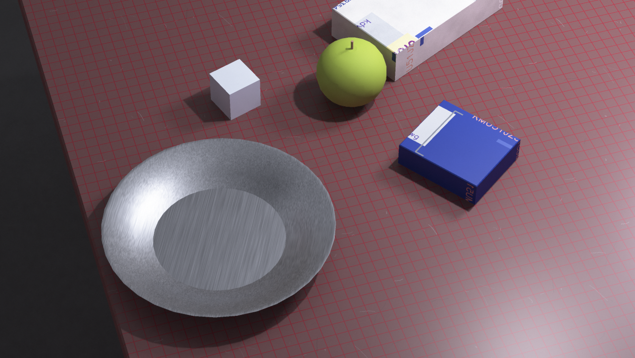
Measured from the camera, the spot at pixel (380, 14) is 1.76 meters away.
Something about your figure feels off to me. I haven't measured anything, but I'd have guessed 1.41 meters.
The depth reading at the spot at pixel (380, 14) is 1.76 meters.
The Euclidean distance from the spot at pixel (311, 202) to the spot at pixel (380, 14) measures 0.25 meters.
